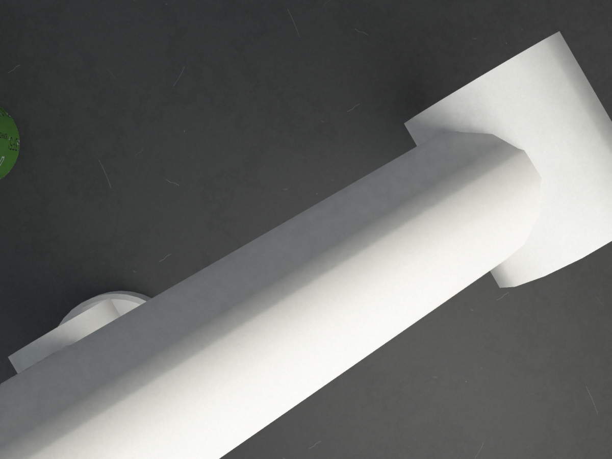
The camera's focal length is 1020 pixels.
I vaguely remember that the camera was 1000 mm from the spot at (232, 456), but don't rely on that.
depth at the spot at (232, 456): 864 mm
